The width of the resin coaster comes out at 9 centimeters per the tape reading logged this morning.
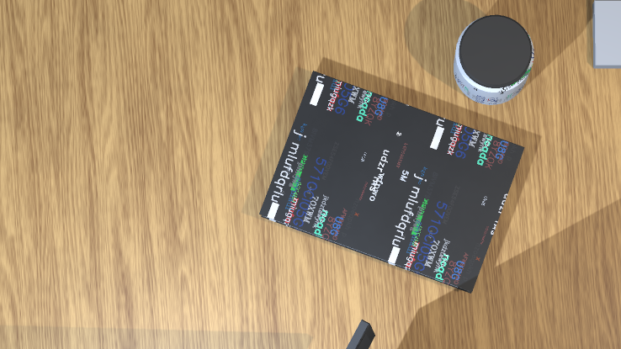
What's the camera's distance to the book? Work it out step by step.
Physical size ≈ 17.0 cm
Opposite edges: (365, 254), (418, 108)
Size in pixels = √((418 - 365)² + (254 - 108)²) = 155 px
Focal length ≈ 1860 px
Depth = focal length × physical size / size in pixels = 1860 × 17.0 / 155 = 204.0 cm
